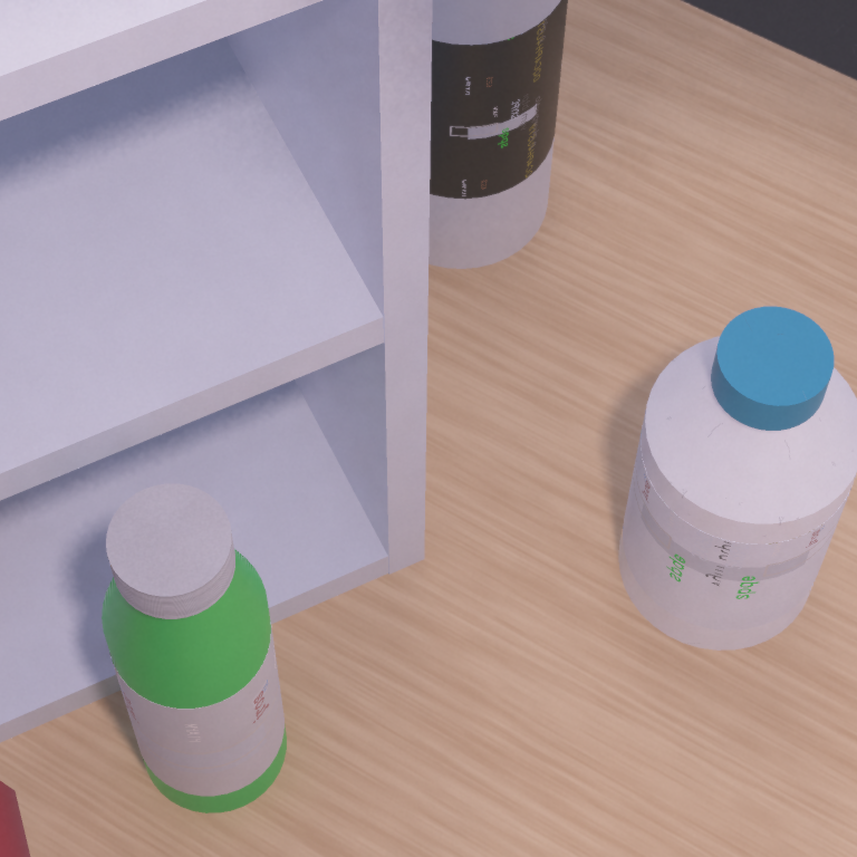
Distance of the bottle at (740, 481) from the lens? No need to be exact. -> I'd say 56cm.
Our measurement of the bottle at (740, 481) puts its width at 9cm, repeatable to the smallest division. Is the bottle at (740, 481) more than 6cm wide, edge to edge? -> yes
